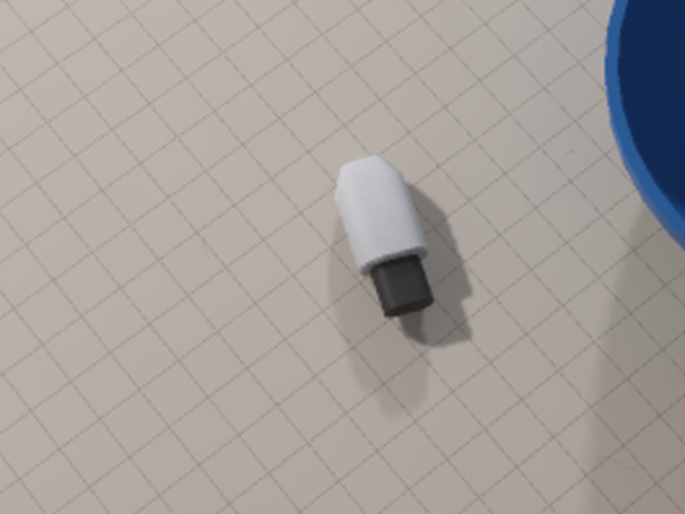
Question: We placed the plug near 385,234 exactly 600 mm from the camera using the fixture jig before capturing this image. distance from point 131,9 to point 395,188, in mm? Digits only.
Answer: 116

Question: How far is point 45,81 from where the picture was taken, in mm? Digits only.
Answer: 632

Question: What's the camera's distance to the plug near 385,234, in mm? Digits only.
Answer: 600

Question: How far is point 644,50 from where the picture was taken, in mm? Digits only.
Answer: 615

